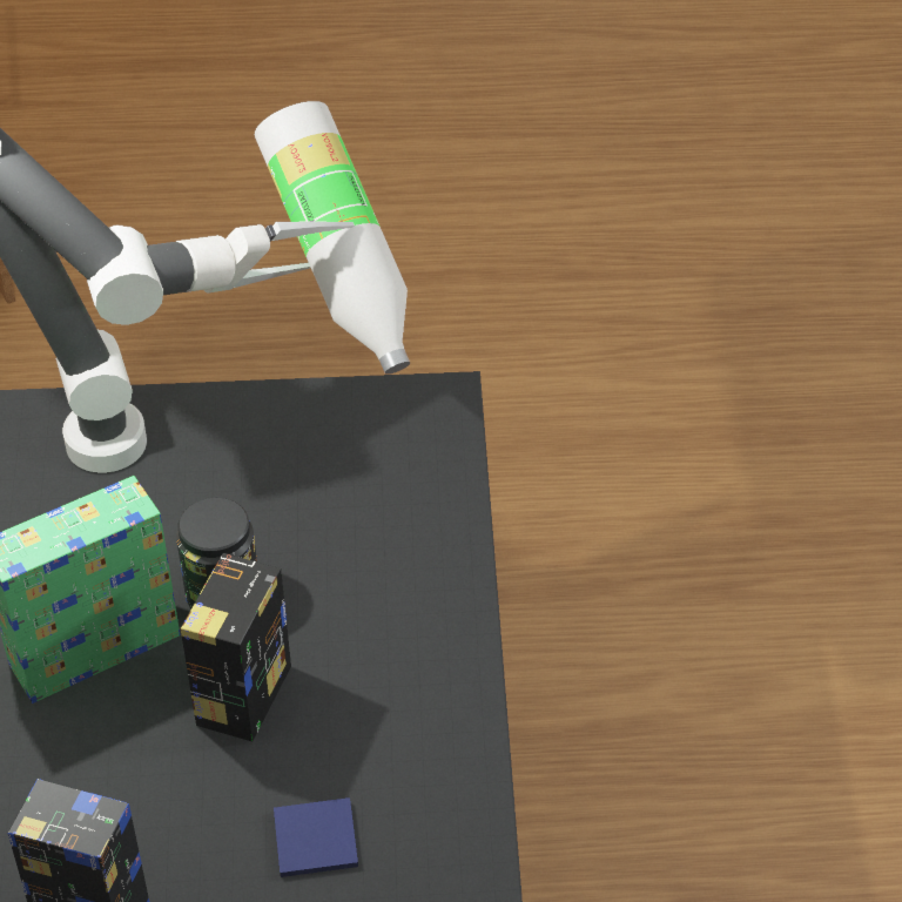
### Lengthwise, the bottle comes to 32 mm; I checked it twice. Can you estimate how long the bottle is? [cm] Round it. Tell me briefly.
That 32 mm doesn't fit this picture. I'd estimate 32cm.

